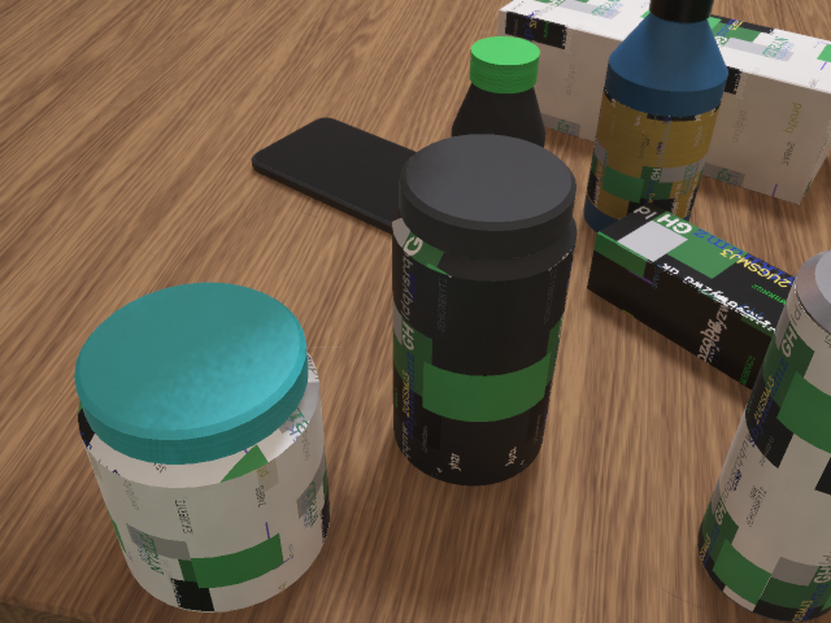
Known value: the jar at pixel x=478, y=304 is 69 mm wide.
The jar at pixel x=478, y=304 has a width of 69 mm.
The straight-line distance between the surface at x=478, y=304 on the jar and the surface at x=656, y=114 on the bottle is 226 mm.
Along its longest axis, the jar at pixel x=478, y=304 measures 155 mm.
